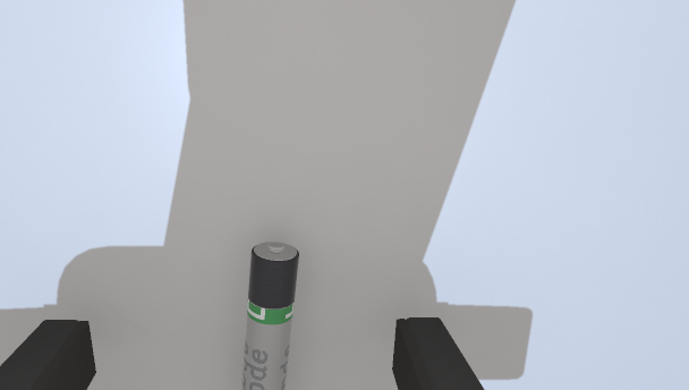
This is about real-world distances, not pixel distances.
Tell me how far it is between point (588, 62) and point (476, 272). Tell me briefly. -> Estimated: 2.1 inches.
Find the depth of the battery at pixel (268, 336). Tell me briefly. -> The depth is 4 inches.
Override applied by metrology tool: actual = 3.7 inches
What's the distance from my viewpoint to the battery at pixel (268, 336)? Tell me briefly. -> 3.7 inches, as you mentioned.
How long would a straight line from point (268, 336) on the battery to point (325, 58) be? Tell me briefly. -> I get 2.2 inches.
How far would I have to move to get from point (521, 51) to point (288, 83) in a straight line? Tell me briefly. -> Straight line: 1.8 inches.
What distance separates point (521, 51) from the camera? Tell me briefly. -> The depth is 3.7 inches.
